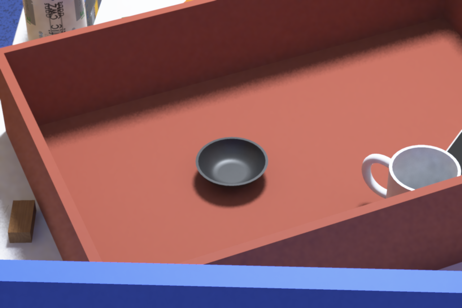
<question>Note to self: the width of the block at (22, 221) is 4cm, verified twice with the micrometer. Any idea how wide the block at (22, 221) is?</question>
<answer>4cm</answer>
